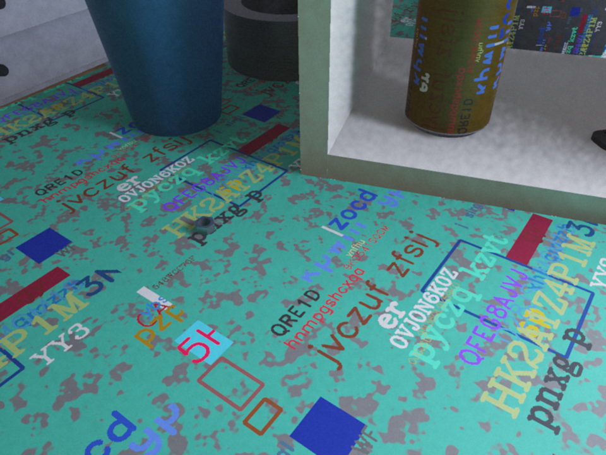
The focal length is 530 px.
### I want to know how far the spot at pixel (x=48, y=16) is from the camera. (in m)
1.169 meters

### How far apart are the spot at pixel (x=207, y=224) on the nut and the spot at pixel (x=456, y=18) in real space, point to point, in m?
0.172 meters

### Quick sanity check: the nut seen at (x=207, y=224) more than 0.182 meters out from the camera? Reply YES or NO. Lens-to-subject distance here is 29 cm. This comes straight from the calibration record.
YES

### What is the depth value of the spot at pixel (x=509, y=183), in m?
0.289 meters

